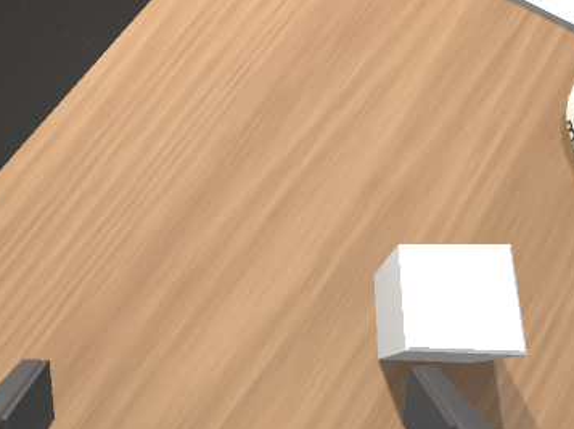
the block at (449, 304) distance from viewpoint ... 118 millimetres.
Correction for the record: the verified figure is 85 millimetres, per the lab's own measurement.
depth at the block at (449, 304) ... 85 millimetres.
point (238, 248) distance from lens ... 117 millimetres.
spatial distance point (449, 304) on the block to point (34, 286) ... 97 millimetres.
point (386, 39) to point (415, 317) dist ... 88 millimetres.
